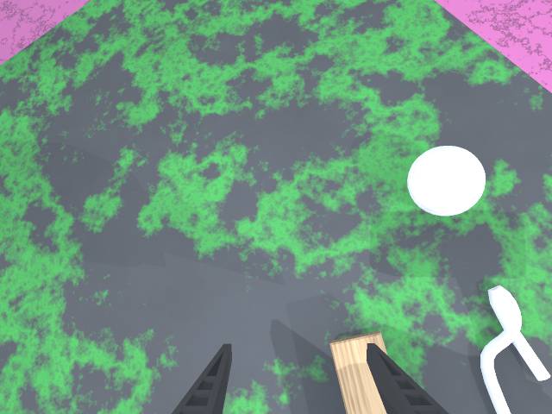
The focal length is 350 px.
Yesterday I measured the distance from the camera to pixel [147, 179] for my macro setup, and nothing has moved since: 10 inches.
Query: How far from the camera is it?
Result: 10 inches
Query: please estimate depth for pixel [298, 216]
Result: 8.7 inches
